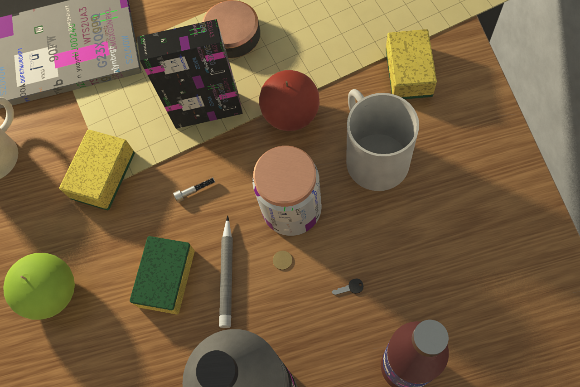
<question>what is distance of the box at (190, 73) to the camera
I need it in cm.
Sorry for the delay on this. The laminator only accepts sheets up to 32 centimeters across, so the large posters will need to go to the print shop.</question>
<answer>about 78.4 centimeters</answer>
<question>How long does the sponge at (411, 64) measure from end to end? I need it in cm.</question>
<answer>about 9.6 centimeters</answer>
